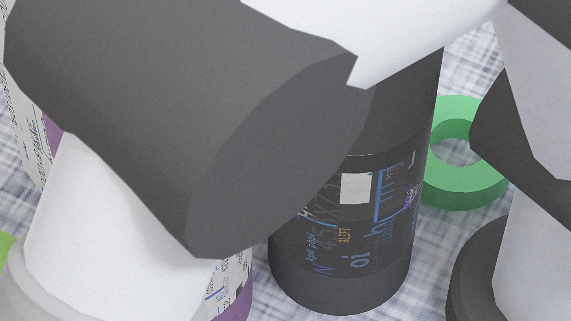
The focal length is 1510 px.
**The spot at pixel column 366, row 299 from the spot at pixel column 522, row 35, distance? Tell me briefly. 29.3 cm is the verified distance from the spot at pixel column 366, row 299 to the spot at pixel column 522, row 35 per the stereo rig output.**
29.3 cm, going by the figure you gave.

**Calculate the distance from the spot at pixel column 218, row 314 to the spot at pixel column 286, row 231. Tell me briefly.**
I get 4.9 cm.

